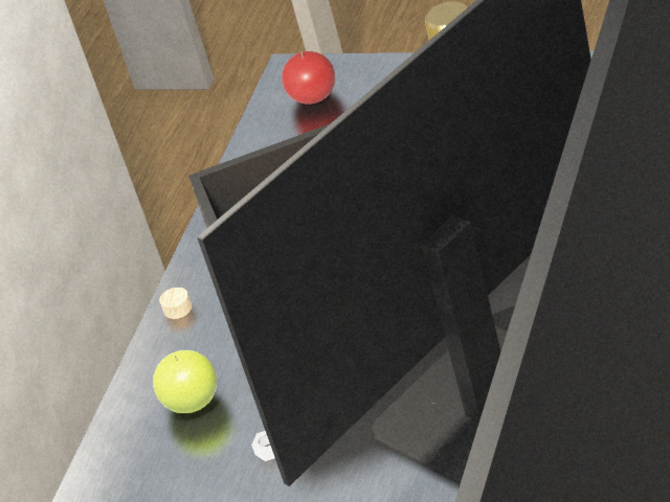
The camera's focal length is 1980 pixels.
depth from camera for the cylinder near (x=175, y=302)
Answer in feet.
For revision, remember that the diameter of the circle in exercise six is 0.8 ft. About 8.4 ft from the camera.
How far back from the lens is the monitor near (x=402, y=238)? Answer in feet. That's 7 ft.
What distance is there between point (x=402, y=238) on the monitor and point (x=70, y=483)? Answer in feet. Roughly 1.8 ft in a straight line.
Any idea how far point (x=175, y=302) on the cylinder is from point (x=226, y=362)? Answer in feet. Straight line: 0.4 ft.
